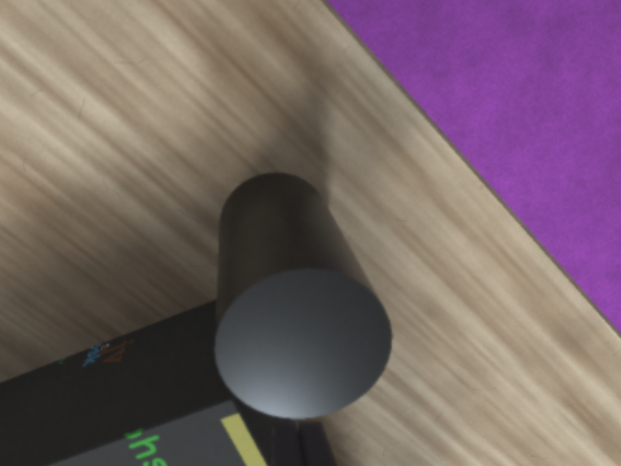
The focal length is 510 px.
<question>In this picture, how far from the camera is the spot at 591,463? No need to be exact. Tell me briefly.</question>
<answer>The camera is separated from the spot at 591,463 by 29 cm.</answer>
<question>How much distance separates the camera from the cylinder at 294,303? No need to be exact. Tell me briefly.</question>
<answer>The range from the camera to the cylinder at 294,303 is 13 cm.</answer>
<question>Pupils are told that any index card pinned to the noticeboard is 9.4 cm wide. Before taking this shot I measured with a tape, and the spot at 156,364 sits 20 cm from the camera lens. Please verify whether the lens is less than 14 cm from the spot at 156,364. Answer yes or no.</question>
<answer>no</answer>
